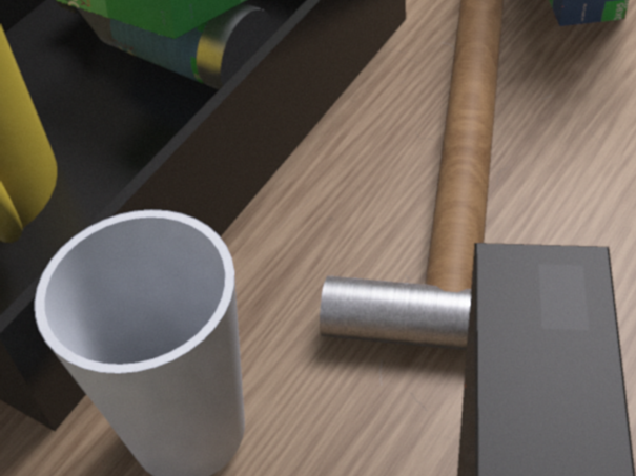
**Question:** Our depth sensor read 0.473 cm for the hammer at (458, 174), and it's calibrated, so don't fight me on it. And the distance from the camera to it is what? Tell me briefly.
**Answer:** I think there's been a mix-up: it looks like 0.473m, not 0.473 cm.

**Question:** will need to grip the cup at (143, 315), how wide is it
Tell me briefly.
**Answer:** Around 0.063m, I'd say.

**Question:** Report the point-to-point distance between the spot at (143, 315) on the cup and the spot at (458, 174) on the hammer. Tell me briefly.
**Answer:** It comes to 0.162m.

